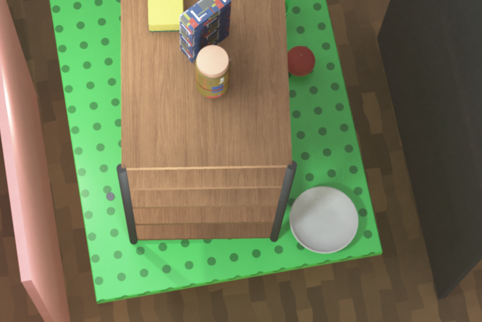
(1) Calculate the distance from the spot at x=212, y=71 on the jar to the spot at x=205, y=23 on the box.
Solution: 0.3 ft
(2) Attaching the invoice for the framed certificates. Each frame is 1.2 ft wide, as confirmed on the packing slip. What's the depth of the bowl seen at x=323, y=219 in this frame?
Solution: 10.2 ft
